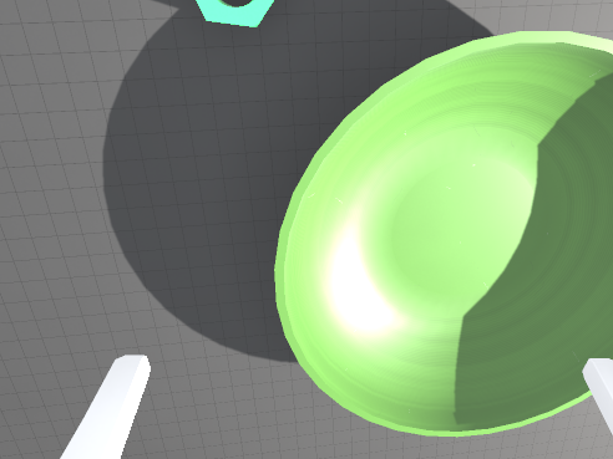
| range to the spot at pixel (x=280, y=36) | 0.162 metres |
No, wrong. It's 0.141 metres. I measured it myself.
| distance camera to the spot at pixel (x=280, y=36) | 0.141 metres |
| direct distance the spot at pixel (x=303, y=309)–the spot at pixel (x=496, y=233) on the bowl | 0.075 metres |
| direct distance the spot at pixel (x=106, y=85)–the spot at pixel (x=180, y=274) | 0.065 metres |
